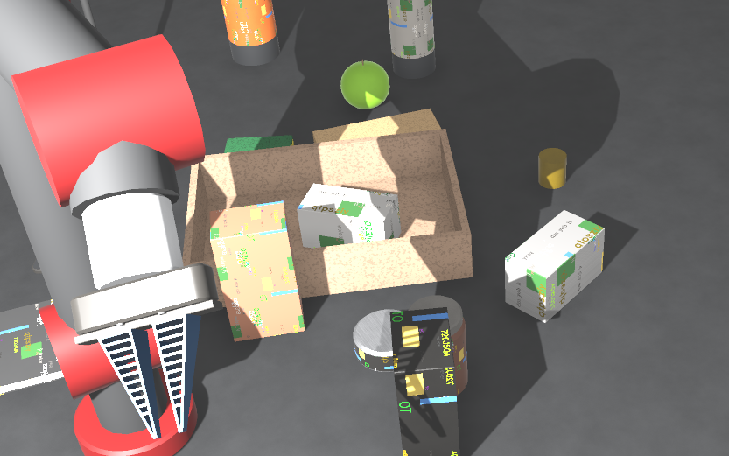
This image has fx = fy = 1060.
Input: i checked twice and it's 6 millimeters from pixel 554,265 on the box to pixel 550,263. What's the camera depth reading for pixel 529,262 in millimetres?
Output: 1198
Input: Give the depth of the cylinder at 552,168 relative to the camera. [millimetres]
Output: 1397
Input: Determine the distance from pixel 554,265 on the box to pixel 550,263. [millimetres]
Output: 6
